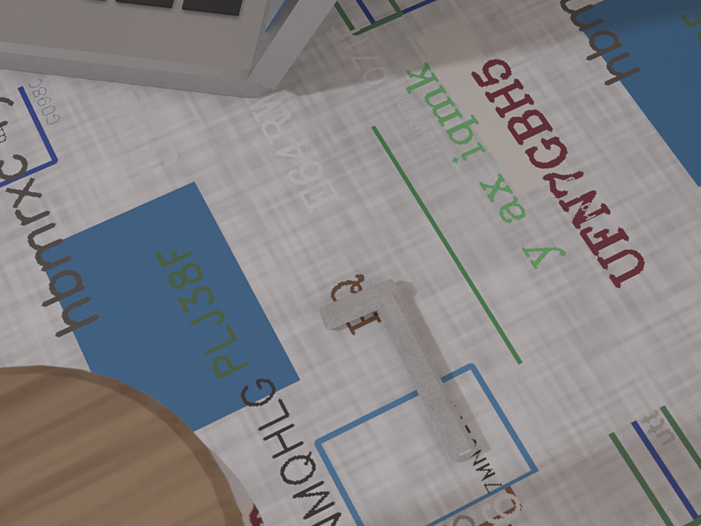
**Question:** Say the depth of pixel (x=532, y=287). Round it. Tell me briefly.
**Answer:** 33 centimetres or so.

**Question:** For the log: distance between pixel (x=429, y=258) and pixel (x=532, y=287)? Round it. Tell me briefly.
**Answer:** Estimated: 3 centimetres.

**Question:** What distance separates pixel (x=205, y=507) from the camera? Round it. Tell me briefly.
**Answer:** Around 16 centimetres.

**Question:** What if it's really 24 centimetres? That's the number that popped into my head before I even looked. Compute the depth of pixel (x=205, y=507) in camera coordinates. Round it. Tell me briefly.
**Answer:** About 16 centimetres.

